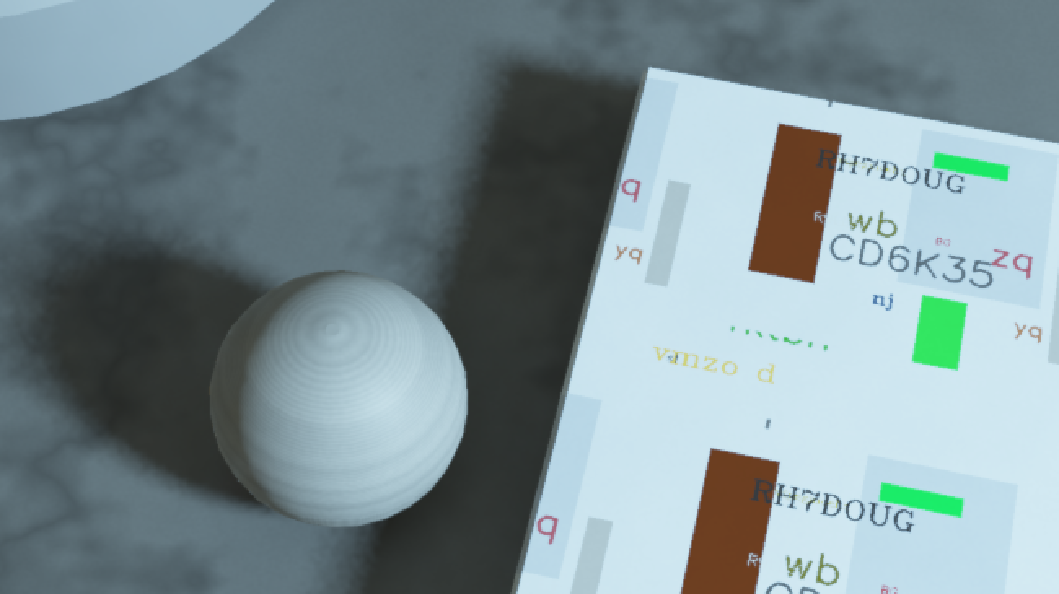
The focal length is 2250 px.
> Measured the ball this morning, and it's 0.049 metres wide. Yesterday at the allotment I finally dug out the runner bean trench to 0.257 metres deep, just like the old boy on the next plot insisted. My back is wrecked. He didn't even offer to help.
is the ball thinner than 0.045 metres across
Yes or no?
no
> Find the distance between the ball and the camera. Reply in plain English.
It's 0.419 metres away.
